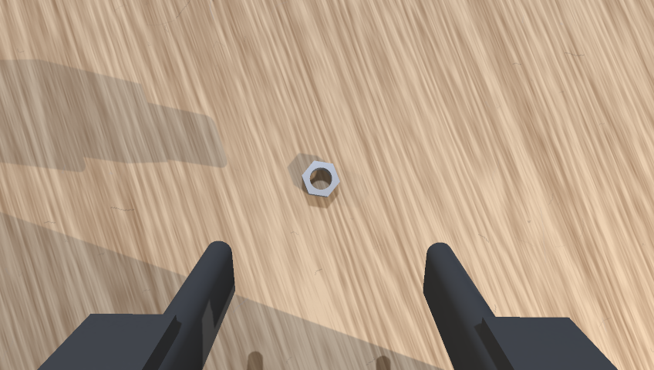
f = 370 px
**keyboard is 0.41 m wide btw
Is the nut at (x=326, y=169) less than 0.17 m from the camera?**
no

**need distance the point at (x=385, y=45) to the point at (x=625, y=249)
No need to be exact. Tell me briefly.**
Around 0.2 m, point to point.

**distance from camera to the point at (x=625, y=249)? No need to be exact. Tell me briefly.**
About 0.23 m from the camera.

